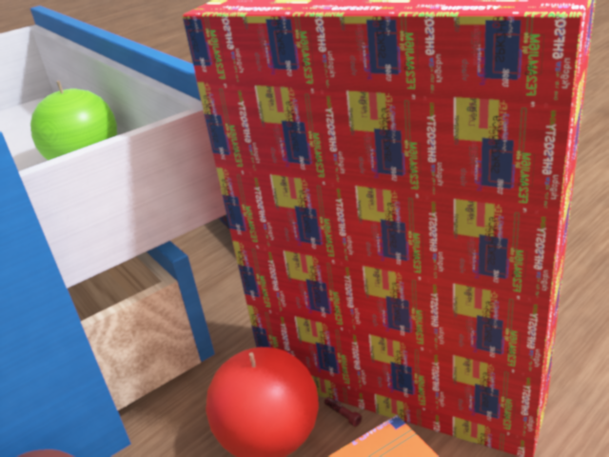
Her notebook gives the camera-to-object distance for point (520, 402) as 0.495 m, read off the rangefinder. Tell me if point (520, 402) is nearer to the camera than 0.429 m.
no
